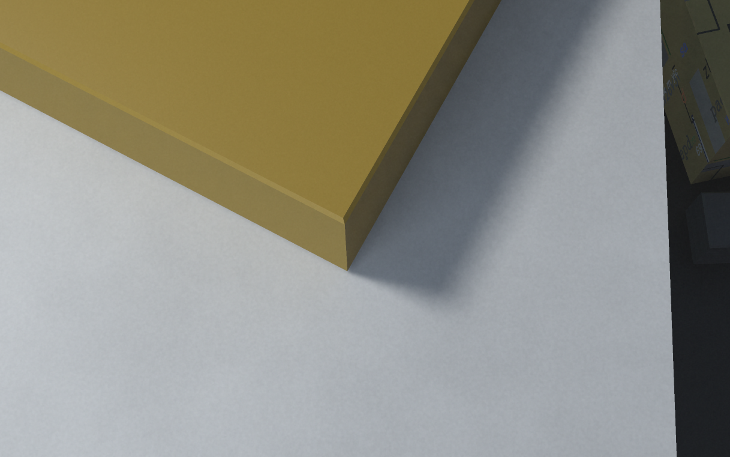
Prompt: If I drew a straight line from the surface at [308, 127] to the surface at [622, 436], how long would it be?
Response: 9.1 cm

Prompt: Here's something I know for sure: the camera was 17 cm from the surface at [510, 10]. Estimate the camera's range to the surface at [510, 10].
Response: 17 cm

